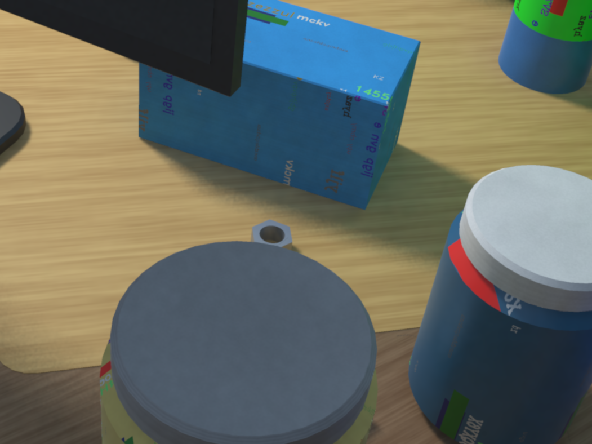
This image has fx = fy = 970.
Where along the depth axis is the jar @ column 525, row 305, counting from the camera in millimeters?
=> 357 mm
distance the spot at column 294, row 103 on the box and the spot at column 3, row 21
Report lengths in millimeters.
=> 233 mm
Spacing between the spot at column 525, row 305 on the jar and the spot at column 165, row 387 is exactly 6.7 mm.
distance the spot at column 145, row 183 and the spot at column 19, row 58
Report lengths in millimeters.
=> 137 mm
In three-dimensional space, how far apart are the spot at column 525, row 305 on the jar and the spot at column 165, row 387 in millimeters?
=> I think there's been a mix-up: it looks like 155 mm, not 6.7 mm.
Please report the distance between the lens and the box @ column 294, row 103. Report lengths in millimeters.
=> 495 mm
